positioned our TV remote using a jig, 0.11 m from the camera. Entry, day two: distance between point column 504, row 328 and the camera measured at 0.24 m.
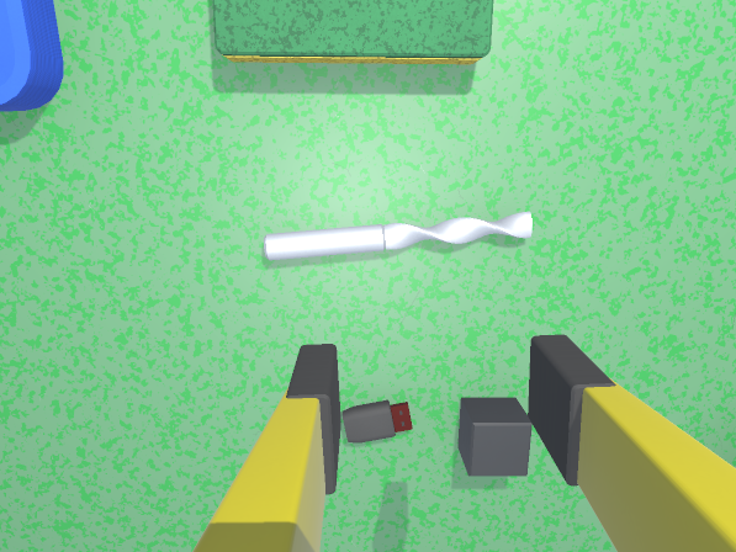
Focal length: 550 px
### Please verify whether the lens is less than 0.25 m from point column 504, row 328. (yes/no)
yes

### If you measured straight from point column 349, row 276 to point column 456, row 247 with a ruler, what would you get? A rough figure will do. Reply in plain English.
0.05 m

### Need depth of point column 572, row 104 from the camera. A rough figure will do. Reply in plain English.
0.22 m from the camera.

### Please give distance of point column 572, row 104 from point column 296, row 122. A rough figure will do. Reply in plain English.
Straight line: 0.11 m.

